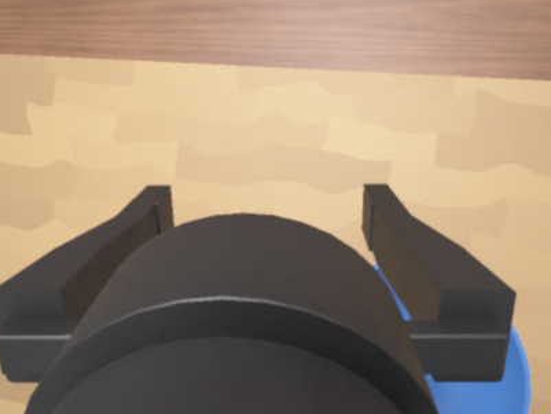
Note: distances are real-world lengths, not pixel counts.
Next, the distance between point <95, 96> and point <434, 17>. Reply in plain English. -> A straight line from point <95, 96> to point <434, 17> would be 27.3 cm long.
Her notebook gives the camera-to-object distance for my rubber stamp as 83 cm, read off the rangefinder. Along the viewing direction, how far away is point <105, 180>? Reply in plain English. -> Measured from the camera, point <105, 180> is 37.5 cm away.
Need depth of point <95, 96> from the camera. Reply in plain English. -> Seen from the camera, point <95, 96> lies at a depth of 37.5 cm.
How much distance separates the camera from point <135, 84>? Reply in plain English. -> Relative to the camera, point <135, 84> sits at a depth of 36.8 cm.
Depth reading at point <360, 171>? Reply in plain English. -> The distance between the lens and point <360, 171> is 33.8 cm.
